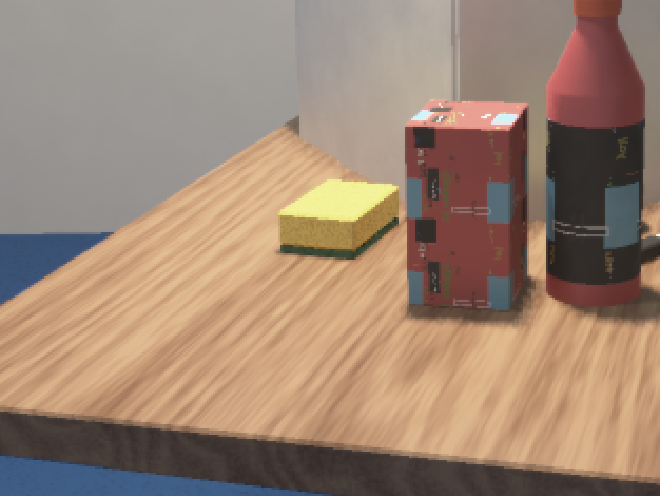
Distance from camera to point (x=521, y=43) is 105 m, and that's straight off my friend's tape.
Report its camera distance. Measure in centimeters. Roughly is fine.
Roughly 105 cm. The 105 m figure must have the wrong number or unit.
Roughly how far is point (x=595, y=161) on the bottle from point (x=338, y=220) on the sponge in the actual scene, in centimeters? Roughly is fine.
21 cm
